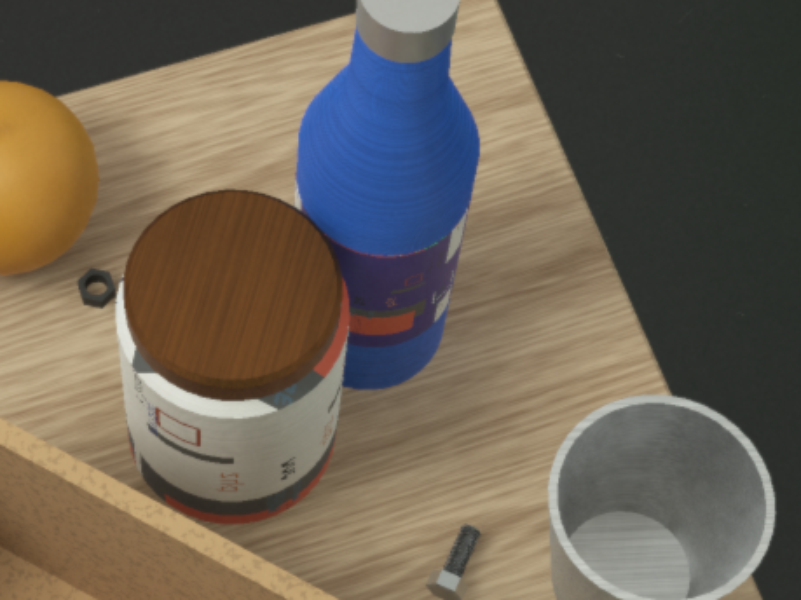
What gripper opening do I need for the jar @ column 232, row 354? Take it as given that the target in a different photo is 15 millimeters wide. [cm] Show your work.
Distance ≈ 75.5 cm
Edge pixels: (121, 357), (344, 357)
Apparent size = 344 - 121 = 223 px
Focal length ≈ 2300 px
Actual size = distance * apparent size / focal length = 75.5 * 223 / 2300 = 7.3 cm
